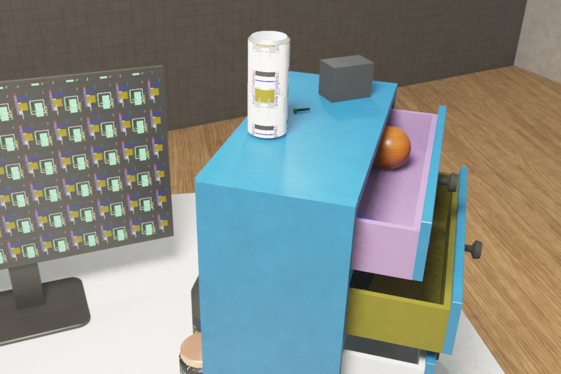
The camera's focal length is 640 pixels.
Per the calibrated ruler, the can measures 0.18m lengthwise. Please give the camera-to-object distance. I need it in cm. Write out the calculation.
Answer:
Actual span ≈ 18.0 cm, as given
Opposite edges: (268, 139), (269, 31)
Span in the image = √((269 - 268)² + (139 - 31)²) = 108 px
Depth = focal length · actual span / span in the image = 640 · 18.0 / 108 = 106.7 cm
